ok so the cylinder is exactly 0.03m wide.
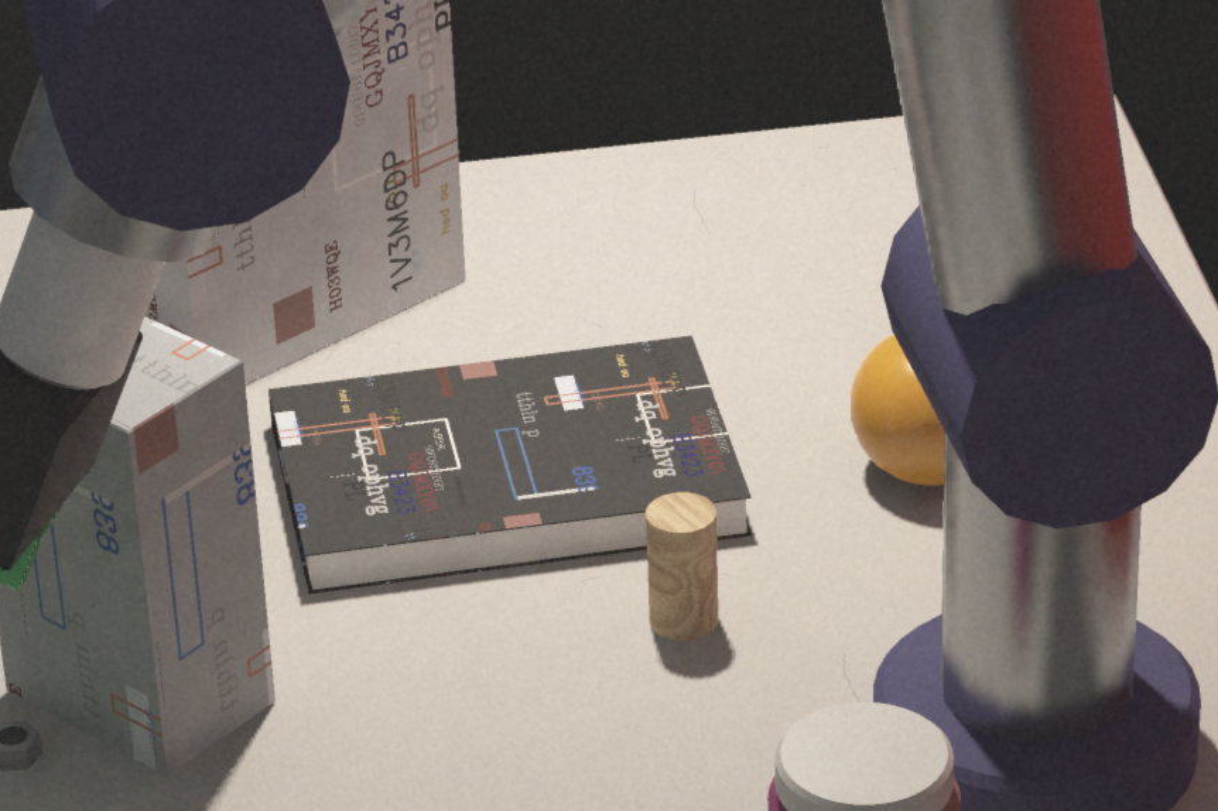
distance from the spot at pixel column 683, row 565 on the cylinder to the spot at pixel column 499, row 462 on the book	0.14m
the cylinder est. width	0.03m
